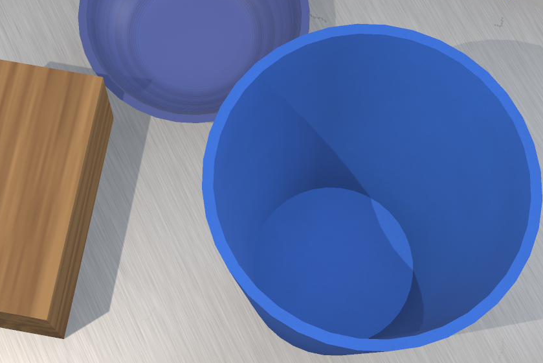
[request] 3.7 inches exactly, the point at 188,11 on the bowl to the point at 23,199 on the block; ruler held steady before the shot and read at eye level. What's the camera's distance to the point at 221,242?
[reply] 10 inches
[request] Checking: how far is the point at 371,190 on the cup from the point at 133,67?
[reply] 3.5 inches
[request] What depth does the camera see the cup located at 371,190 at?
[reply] 13.9 inches
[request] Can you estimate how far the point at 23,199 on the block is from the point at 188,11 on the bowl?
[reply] 3.7 inches
